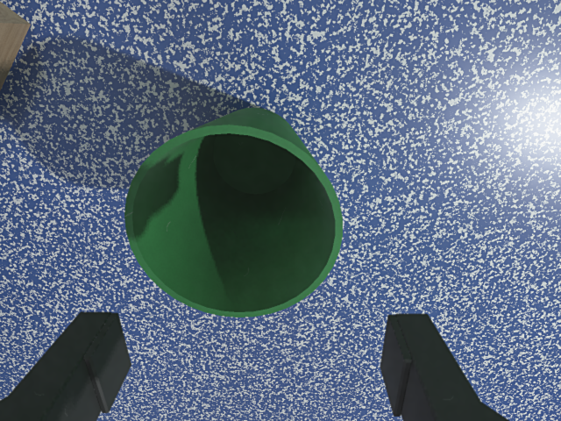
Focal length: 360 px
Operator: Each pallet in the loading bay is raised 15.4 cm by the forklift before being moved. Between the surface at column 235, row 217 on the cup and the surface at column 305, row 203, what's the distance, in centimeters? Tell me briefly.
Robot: Estimated: 4.9 cm.
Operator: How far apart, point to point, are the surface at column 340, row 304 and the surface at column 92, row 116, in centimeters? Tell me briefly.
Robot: Around 22.5 cm.
